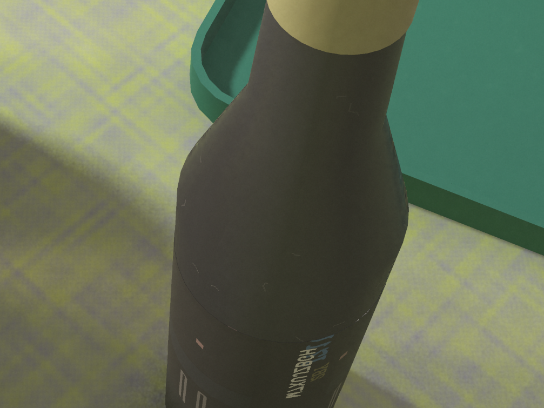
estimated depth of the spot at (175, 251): 0.294 m
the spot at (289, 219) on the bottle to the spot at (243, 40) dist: 0.246 m
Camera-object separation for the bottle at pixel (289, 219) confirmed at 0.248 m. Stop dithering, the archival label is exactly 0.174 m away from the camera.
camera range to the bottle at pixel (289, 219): 0.248 m
